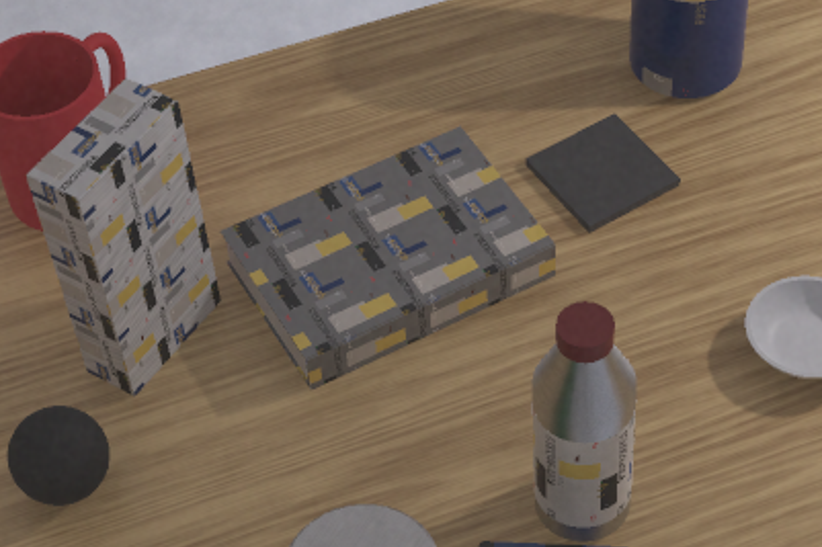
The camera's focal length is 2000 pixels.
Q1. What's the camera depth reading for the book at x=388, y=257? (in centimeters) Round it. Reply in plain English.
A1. Close to 122 cm.

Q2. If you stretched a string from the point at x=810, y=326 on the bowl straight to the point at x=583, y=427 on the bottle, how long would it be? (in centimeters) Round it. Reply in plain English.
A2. Roughly 23 cm in a straight line.

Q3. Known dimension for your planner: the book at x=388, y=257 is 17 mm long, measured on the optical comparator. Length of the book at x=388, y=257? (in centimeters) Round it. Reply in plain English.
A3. It looks closer to 17 cm, so I'd double-check that 17 mm.

